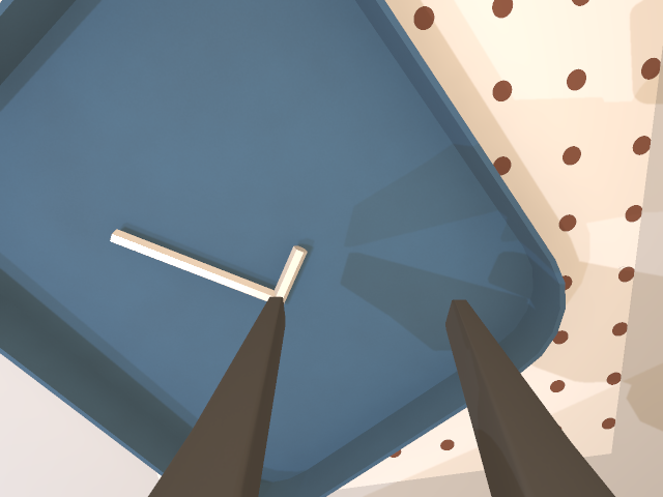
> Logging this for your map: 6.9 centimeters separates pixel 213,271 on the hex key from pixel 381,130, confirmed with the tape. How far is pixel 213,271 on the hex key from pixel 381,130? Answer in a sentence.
The segment joining pixel 213,271 on the hex key and pixel 381,130 has a length of 6.9 centimeters.
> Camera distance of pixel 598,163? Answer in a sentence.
The distance between the lens and pixel 598,163 is 11.5 centimeters.
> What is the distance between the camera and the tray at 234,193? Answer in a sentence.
The tray at 234,193 has a depth from the camera of 11.3 centimeters.
